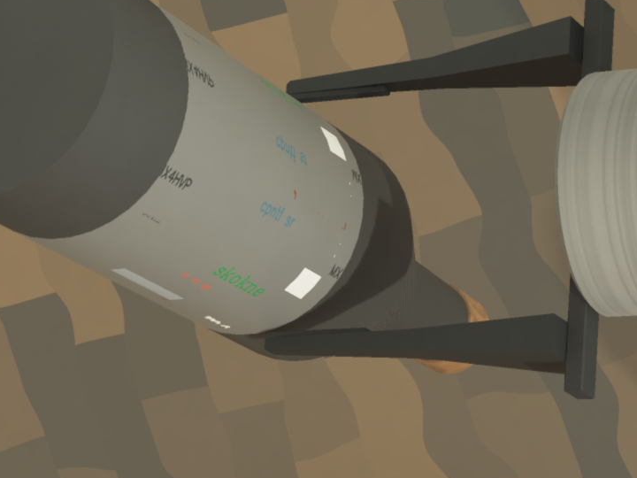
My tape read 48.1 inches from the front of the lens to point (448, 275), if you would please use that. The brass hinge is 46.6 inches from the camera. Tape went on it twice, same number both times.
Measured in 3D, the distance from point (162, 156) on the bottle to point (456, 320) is 10.1 inches.
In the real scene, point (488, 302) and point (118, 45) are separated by 17.5 inches, point to point.
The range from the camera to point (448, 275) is 48.1 inches.
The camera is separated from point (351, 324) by 37.5 inches.
